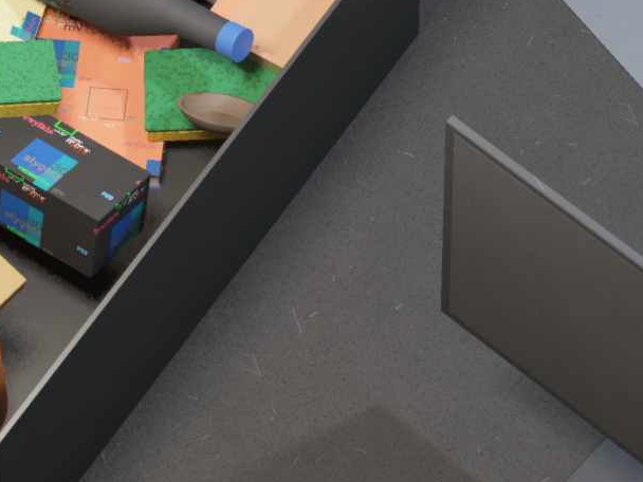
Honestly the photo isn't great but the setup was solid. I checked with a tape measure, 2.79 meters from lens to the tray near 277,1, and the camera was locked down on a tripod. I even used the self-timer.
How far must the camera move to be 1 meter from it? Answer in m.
1.79

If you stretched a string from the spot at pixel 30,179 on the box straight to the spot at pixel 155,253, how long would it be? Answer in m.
0.13

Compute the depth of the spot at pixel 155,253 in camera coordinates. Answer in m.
2.6

